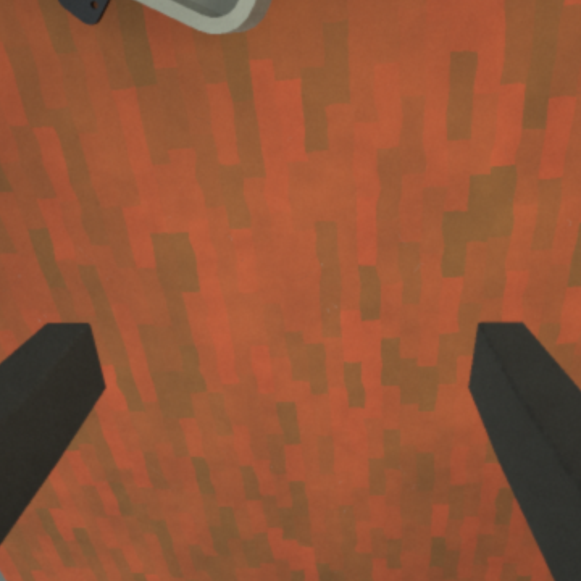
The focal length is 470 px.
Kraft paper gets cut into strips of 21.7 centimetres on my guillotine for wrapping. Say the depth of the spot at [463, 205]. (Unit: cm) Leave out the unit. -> 27.9
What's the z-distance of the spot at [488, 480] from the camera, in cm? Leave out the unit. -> 40.1
